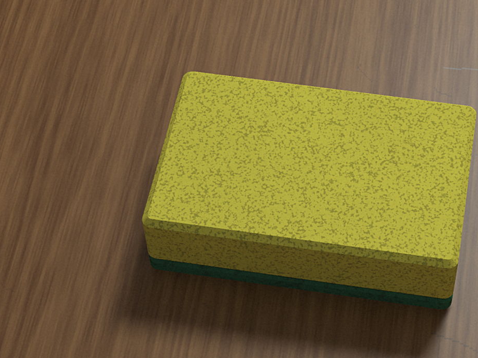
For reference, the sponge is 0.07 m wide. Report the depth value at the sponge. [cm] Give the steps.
Real size ~ 7.0 cm, as given
Edge pixels: (294, 288), (319, 87)
Size in pixels = sqrt((319 - 294)**2 + (288 - 87)**2) = 203 px
Focal length ~ 1350 px
Depth = focal length * real size / size in pixels = 1350 * 7.0 / 203 = 46.6 cm
